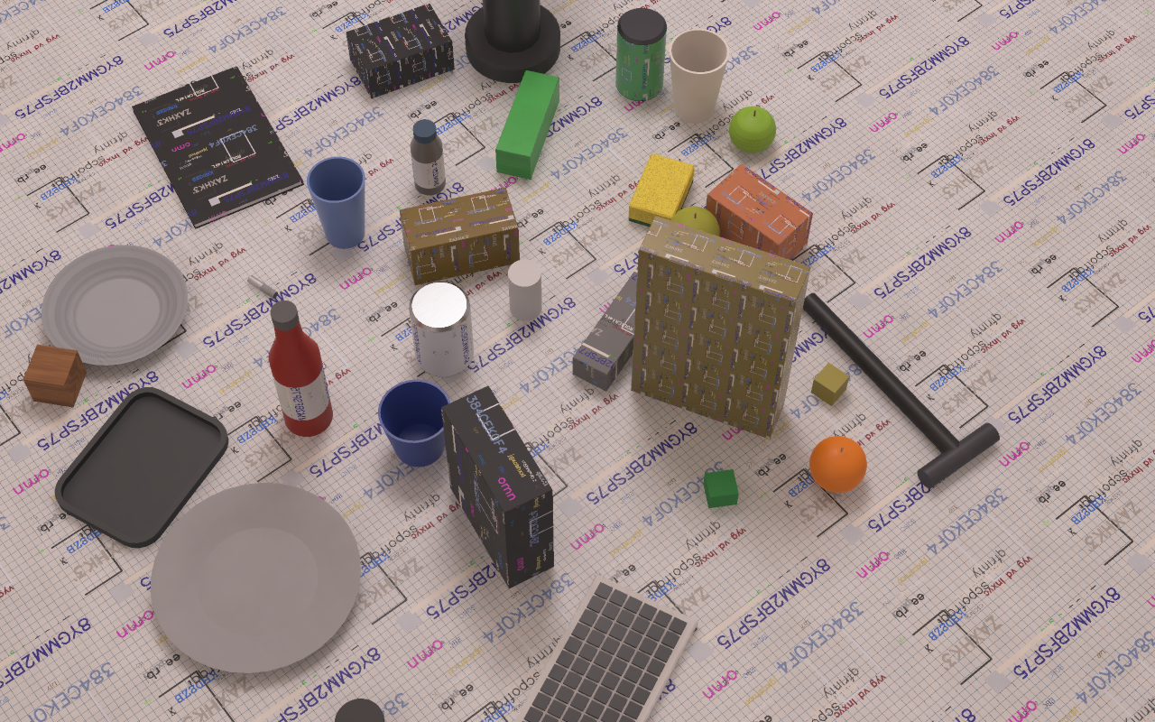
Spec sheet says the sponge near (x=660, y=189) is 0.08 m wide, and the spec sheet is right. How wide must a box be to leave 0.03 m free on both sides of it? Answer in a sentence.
That comes to 0.14 m.
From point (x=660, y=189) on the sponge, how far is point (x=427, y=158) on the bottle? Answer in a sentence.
It comes to 0.37 m.
